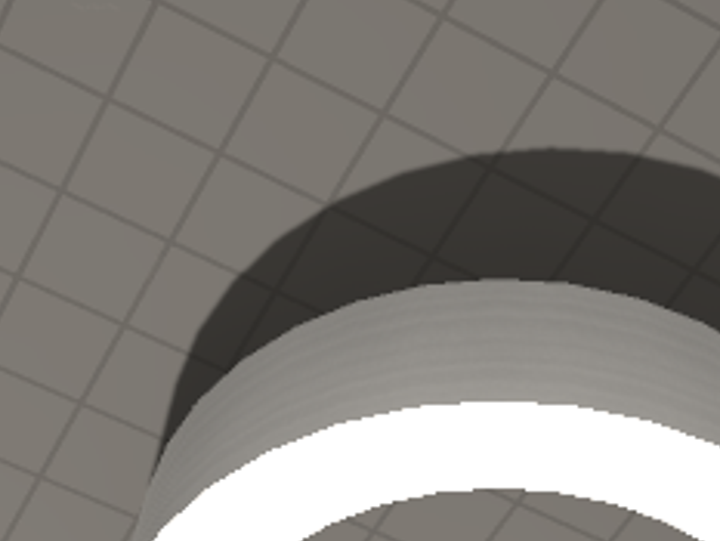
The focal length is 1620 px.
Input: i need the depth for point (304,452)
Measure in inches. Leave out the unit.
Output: 7.1
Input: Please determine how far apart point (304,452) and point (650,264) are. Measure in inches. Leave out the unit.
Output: 1.9
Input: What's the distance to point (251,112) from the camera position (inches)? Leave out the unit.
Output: 7.3
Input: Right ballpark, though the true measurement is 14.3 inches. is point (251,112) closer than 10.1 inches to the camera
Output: no
